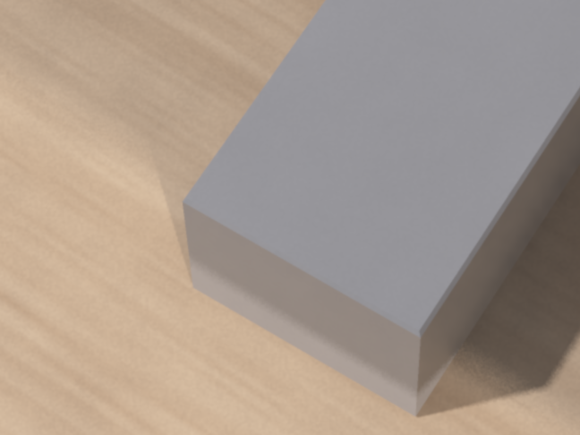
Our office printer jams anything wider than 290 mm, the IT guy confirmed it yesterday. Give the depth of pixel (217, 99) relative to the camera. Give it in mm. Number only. 568
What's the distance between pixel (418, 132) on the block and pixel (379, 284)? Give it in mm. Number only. 31
